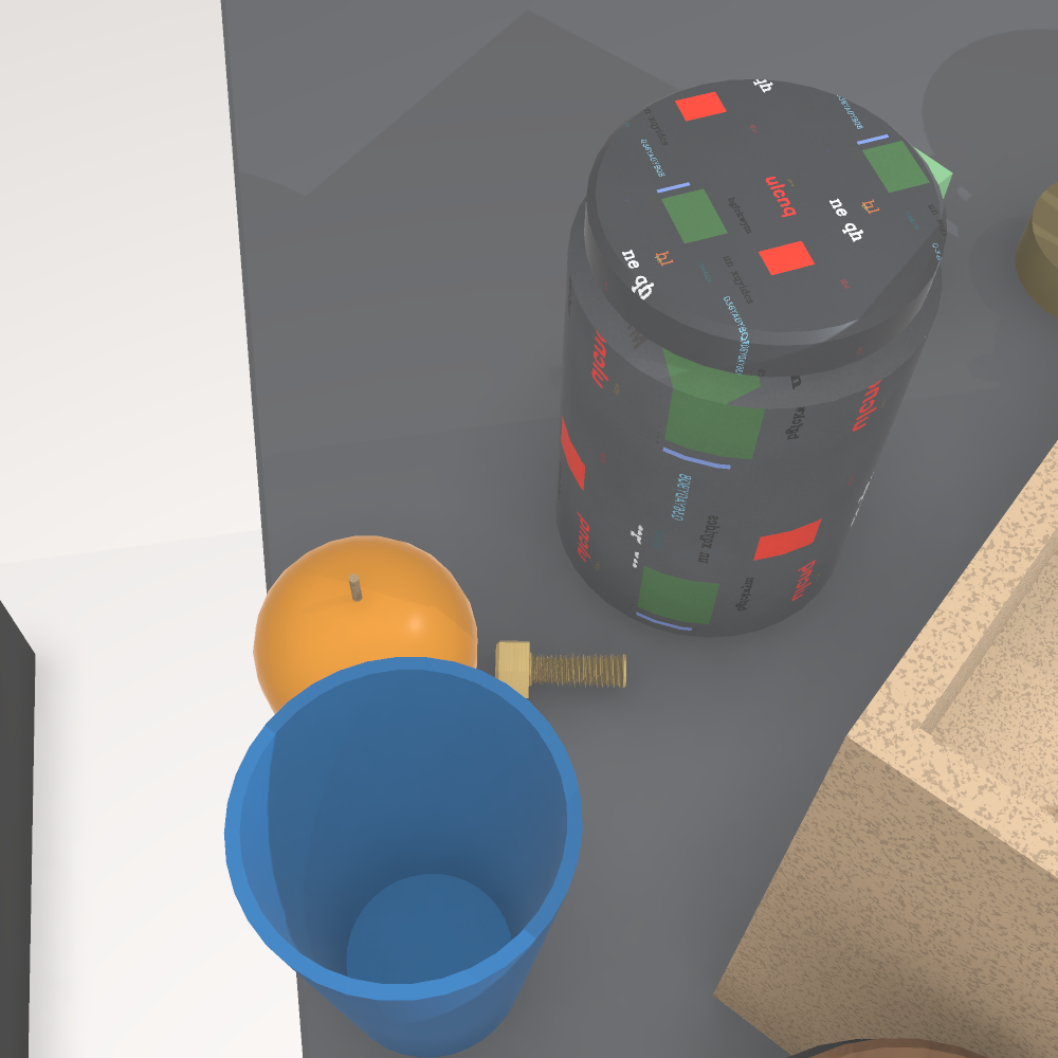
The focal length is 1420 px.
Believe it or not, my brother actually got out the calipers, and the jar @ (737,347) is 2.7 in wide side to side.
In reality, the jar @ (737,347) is 2.7 in wide.
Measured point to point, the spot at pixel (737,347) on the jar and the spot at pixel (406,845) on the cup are 4.9 in apart.
